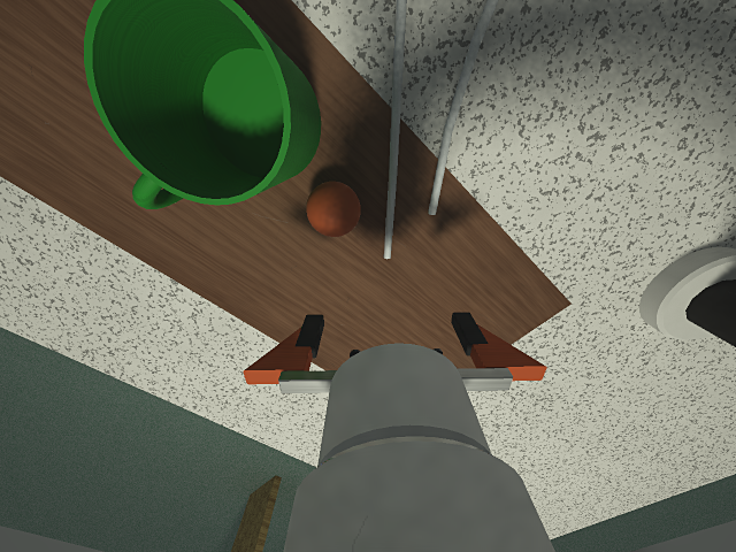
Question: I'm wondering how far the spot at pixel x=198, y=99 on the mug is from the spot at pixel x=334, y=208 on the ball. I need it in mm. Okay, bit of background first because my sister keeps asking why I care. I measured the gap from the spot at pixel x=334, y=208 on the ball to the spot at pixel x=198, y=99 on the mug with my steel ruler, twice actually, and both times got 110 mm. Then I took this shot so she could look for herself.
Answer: In the real scene, the spot at pixel x=334, y=208 on the ball and the spot at pixel x=198, y=99 on the mug are separated by 110 mm, point to point.

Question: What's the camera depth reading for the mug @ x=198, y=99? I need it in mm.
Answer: The distance from the camera to the mug @ x=198, y=99 is 166 mm.

